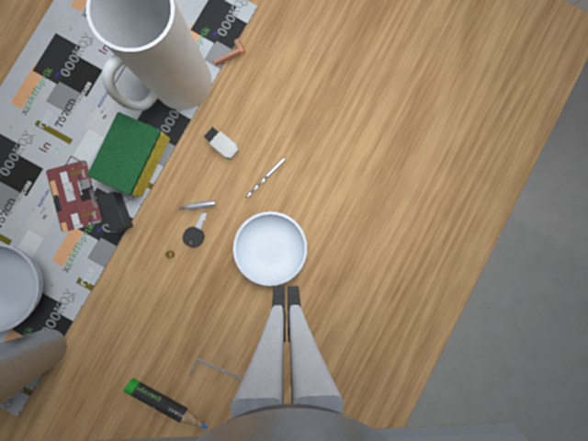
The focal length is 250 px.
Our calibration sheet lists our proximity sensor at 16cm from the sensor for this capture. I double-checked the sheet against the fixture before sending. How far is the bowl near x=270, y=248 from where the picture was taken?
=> The depth of the bowl near x=270, y=248 is 32.7cm.
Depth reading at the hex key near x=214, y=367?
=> The distance between the lens and the hex key near x=214, y=367 is 32.2cm.
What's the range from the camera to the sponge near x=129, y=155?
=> The depth of the sponge near x=129, y=155 is 30cm.
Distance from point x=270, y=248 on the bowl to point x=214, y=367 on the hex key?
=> Straight-line distance, point x=214, y=367 on the hex key to point x=270, y=248 on the bowl: 17.2cm.
